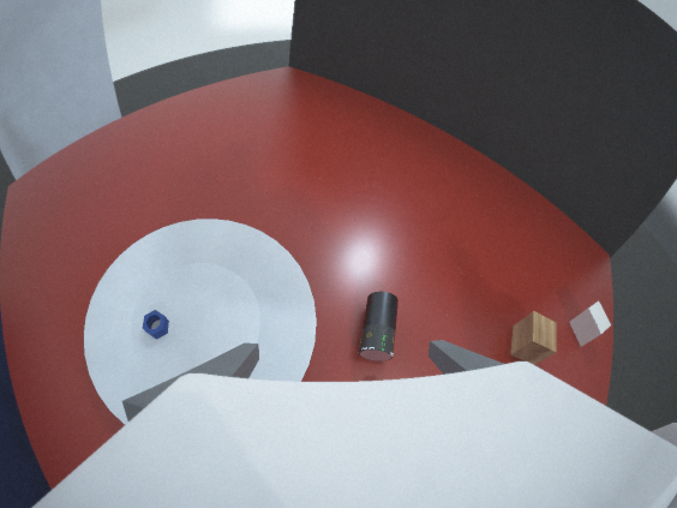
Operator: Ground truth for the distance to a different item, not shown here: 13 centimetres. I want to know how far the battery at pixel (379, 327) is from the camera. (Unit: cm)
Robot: 19.9 centimetres
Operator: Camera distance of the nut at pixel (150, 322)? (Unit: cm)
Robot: 18.4 centimetres
